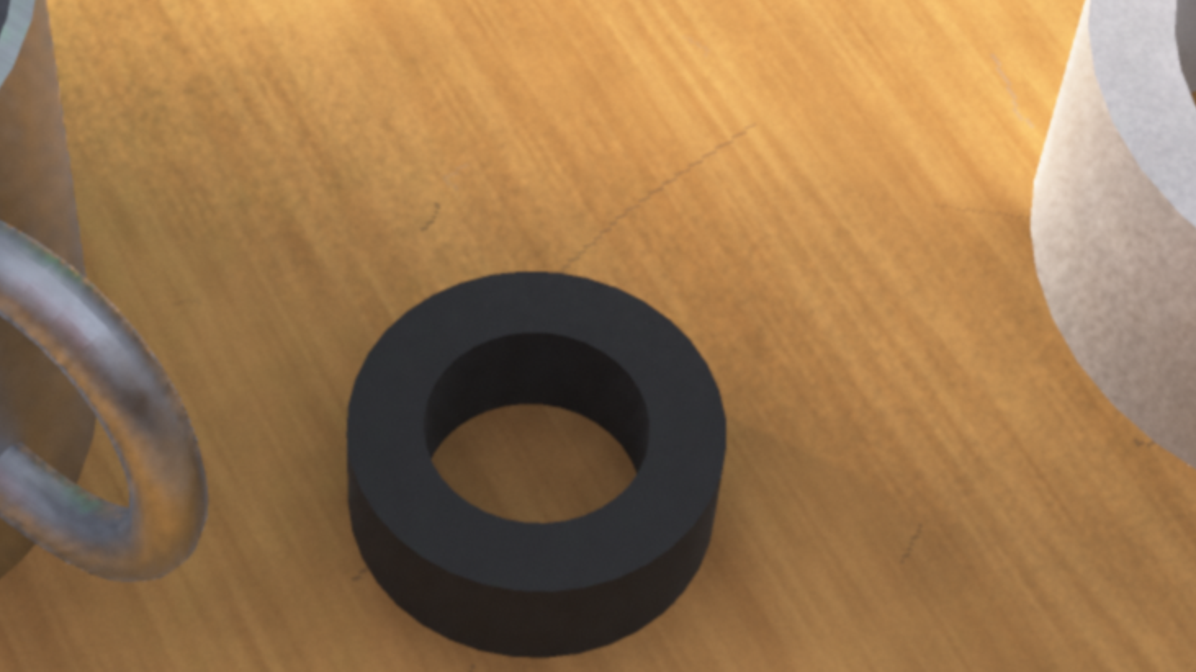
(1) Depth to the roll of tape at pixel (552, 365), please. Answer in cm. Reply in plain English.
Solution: That's 45.1cm.
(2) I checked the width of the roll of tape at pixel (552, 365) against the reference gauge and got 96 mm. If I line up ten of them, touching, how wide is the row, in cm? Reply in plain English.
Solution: Going by the figure you gave, it's 96cm.
